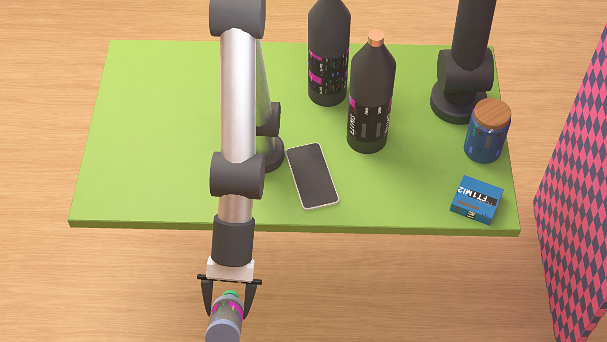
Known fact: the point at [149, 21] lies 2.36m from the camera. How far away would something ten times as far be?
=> 23.6m
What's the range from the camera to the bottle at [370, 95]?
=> ~1.26m
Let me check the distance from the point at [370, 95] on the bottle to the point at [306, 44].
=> ~0.32m
